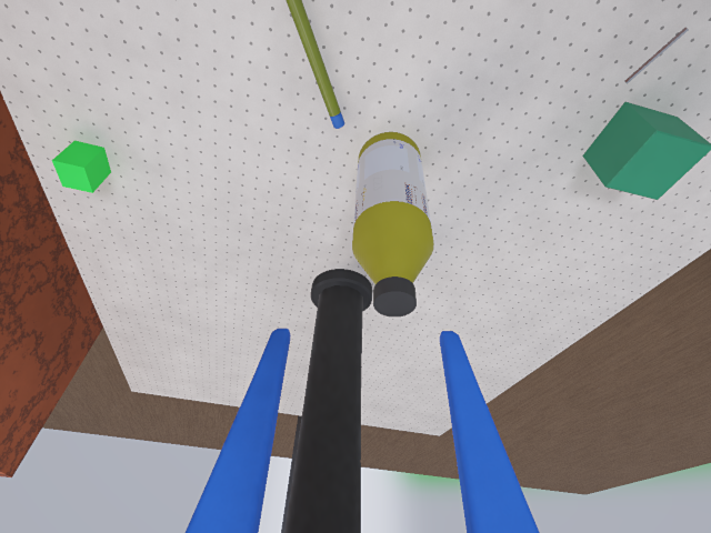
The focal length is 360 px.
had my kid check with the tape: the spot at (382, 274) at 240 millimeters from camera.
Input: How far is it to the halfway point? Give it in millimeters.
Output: 120
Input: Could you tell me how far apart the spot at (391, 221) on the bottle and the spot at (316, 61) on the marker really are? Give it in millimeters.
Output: 143
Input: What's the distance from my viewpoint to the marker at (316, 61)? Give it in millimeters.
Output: 279
